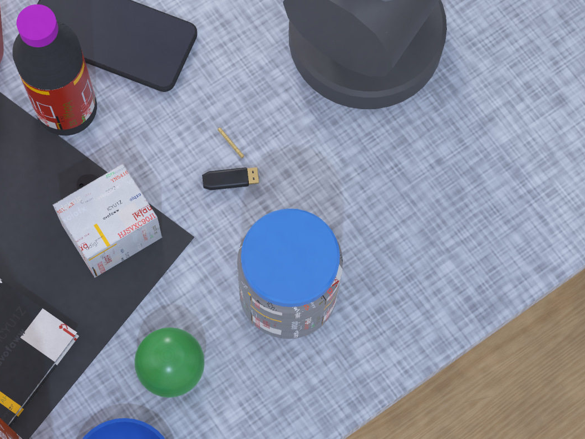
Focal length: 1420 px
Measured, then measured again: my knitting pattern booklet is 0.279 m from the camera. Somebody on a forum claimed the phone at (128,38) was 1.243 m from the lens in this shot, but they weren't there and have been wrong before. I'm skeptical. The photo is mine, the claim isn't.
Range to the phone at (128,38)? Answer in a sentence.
The phone at (128,38) has a depth from the camera of 1.26 m.
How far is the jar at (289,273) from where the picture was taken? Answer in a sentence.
The camera sees the jar at (289,273) at a depth of 1.087 m.
